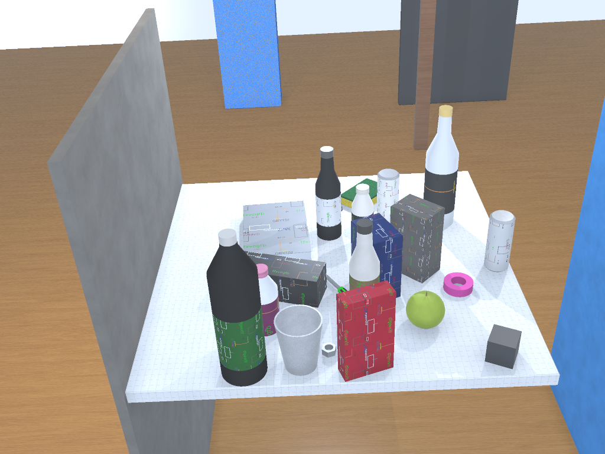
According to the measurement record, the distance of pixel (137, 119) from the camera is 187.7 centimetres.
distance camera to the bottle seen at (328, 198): 205.7 centimetres.
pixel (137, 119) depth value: 187.7 centimetres.
